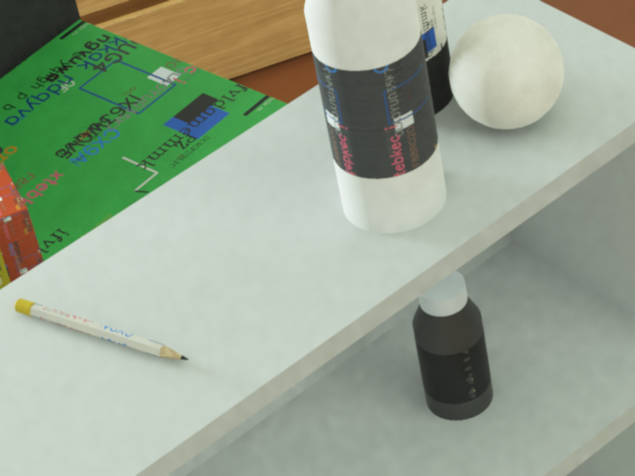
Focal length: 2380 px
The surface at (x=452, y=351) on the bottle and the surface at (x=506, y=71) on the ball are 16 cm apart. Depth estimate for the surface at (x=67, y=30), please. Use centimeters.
Along the camera's viewing axis, the surface at (x=67, y=30) is 174 cm out.
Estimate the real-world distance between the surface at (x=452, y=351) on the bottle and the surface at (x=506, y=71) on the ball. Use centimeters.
The 3D distance between the surface at (x=452, y=351) on the bottle and the surface at (x=506, y=71) on the ball comes to 16 cm.
